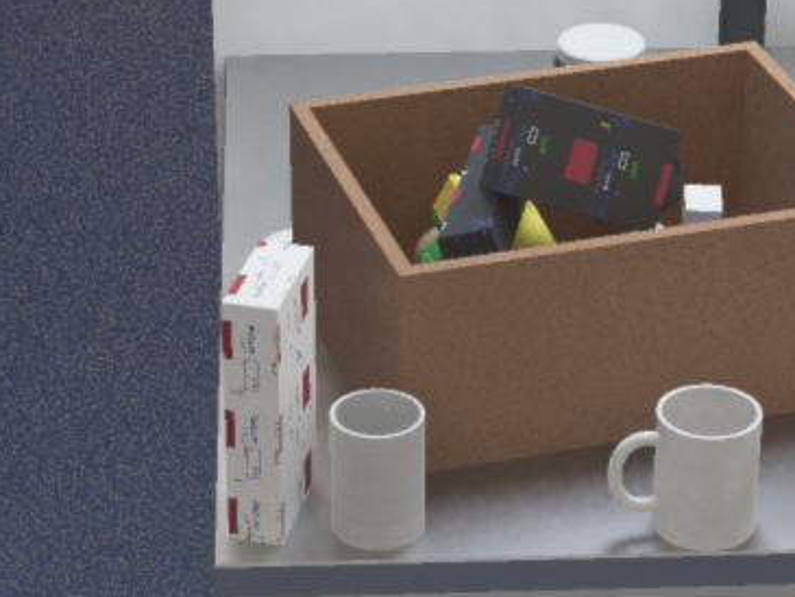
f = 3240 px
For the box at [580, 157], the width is 0.3 ft.
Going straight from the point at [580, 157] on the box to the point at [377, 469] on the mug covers 1 ft.
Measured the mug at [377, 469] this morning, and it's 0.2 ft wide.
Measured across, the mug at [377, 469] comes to 0.2 ft.
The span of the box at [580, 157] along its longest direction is 0.4 ft.
